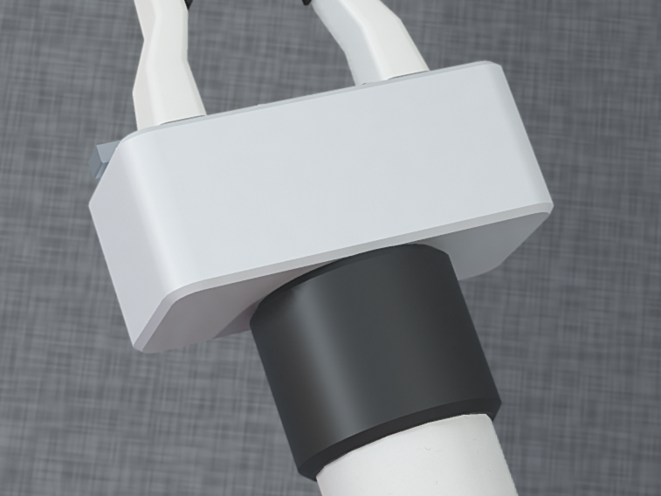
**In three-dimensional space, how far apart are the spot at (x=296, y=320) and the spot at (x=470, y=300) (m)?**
The segment joining the spot at (x=296, y=320) and the spot at (x=470, y=300) has a length of 0.976 m.

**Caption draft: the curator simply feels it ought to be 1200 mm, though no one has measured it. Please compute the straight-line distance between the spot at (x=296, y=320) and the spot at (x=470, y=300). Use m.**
Measured point to point, the spot at (x=296, y=320) and the spot at (x=470, y=300) are 0.976 m apart.

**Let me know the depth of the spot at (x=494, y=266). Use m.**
The depth at the spot at (x=494, y=266) is 0.683 m.

